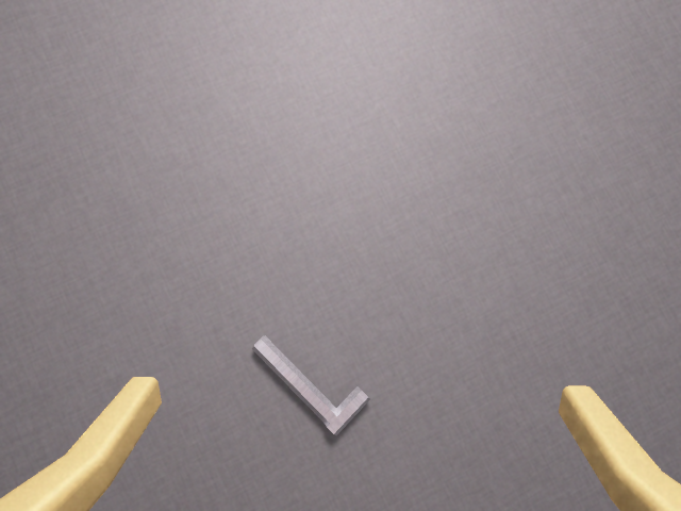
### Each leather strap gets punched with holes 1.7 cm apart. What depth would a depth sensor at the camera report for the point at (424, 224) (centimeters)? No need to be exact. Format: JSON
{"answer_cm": 20}

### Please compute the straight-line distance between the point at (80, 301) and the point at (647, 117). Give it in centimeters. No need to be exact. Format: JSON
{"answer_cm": 26}

